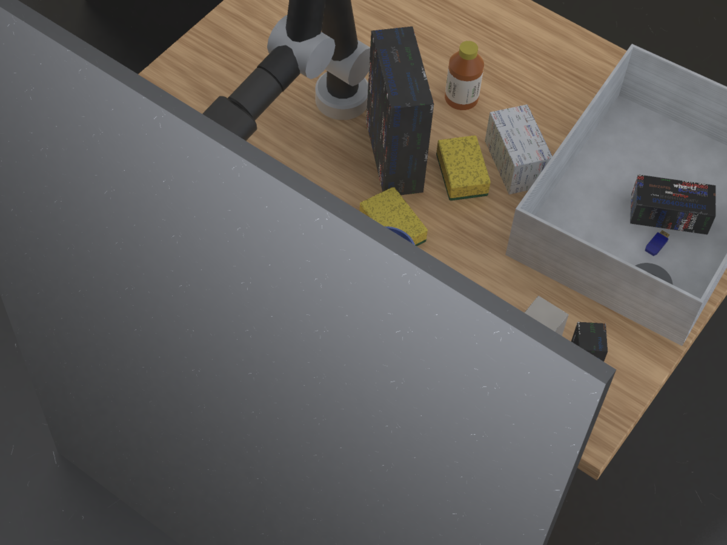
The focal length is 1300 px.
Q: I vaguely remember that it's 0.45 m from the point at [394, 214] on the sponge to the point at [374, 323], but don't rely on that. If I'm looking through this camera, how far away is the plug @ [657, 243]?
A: Somewhere near 2.02 m.
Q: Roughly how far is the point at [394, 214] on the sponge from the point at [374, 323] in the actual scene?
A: My estimate is 0.59 m.
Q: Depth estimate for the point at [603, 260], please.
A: I'd estimate 1.89 m.
